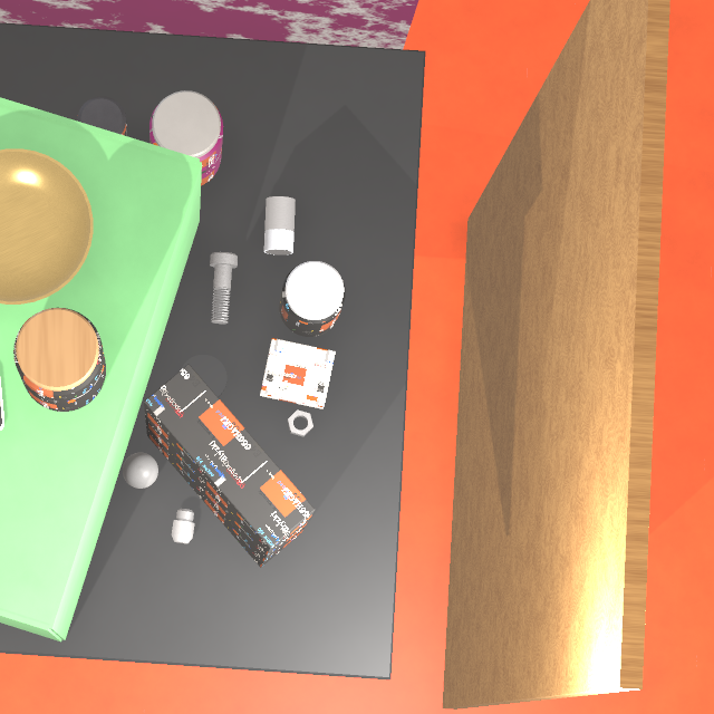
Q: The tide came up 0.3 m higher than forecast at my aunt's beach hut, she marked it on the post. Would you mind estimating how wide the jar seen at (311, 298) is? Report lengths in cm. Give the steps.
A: Distance from the camera ~ 270.8 cm
Opposite edges: (282, 289), (341, 308)
Apparent size = sqrt((341 - 282)**2 + (308 - 289)**2) = 62 px
Focal length ~ 2510 px
Real size = distance from the camera * apparent size / focal length = 270.8 * 62 / 2510 = 6.7 cm
